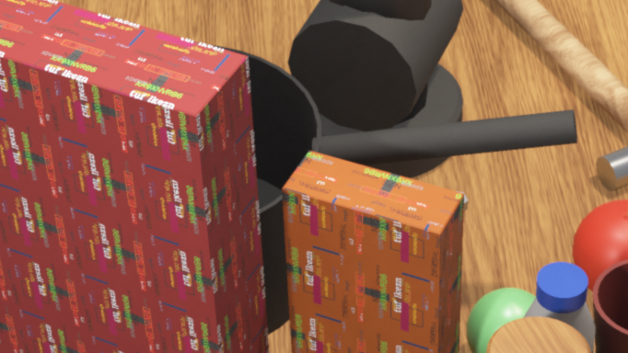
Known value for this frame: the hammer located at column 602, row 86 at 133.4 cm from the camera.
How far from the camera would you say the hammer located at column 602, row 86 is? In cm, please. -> 133.4
